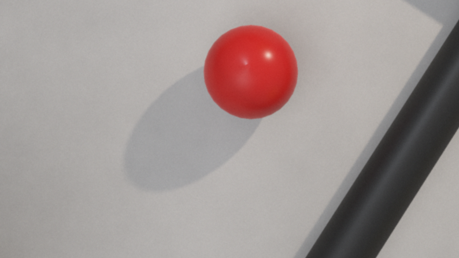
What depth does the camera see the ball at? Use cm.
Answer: Approximately 27.5 centimetres
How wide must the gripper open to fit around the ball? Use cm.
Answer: Approximately 3.8 centimetres
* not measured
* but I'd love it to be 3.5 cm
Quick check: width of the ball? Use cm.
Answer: Approximately 3.8 centimetres
